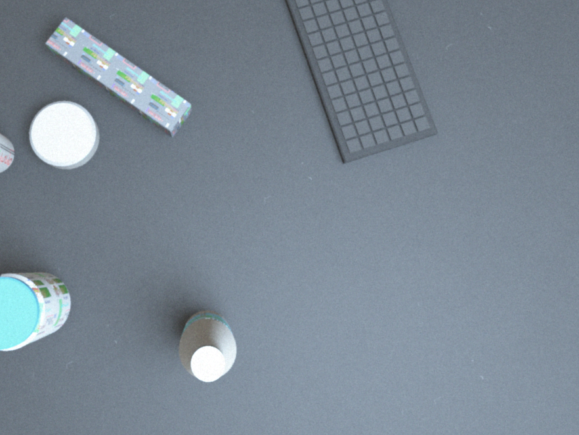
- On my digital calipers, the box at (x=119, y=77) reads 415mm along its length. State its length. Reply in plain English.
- The longest visible dimension of the box at (x=119, y=77) is 415mm.
